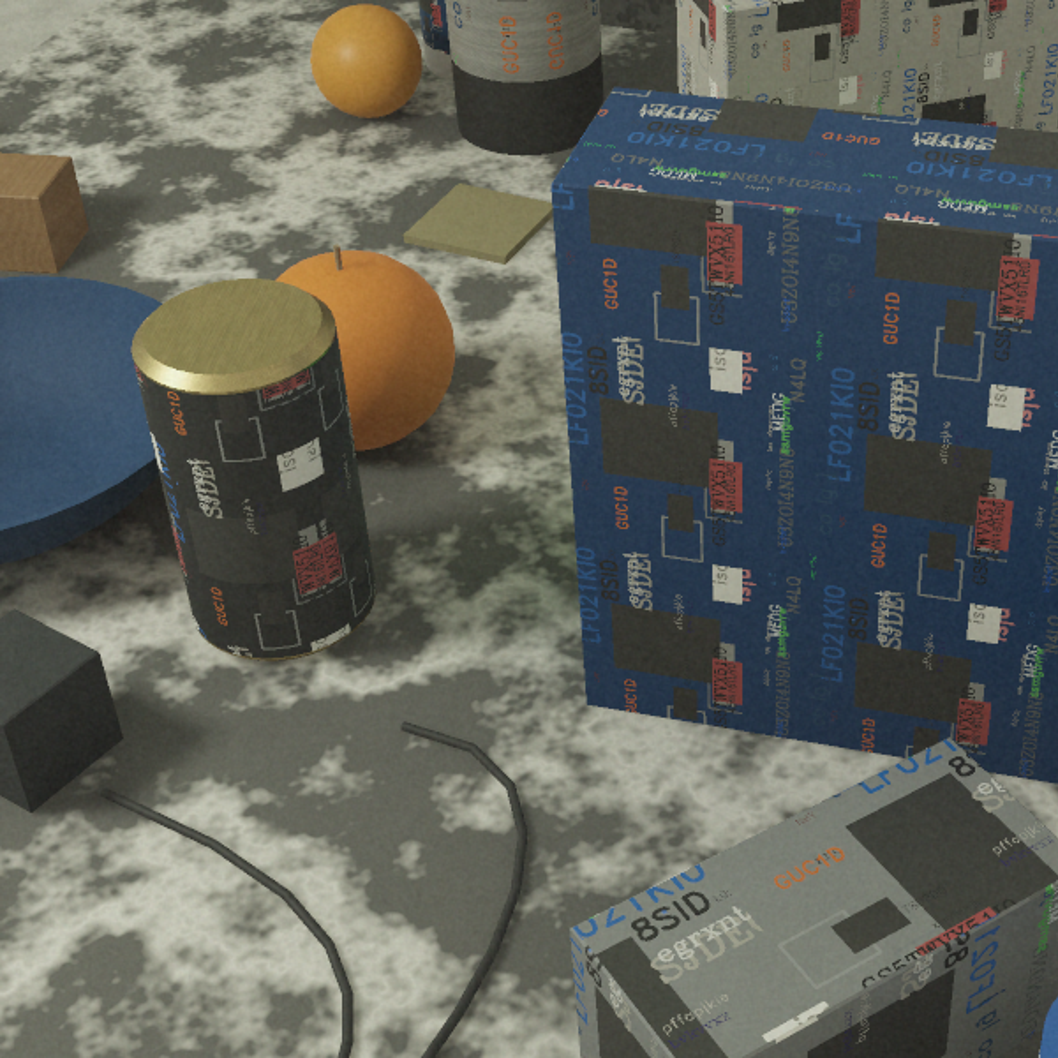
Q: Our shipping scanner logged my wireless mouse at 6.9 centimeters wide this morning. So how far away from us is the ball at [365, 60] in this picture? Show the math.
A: Physical span ~ 5.6 cm
Edge pixels: (326, 21), (407, 102)
Span in the image = sqrt((407 - 326)**2 + (102 - 21)**2) = 115 px
Focal length ~ 1960 px
Distance from the camera = focal length * physical span / span in the image = 1960 * 5.6 / 115 = 95.4 cm
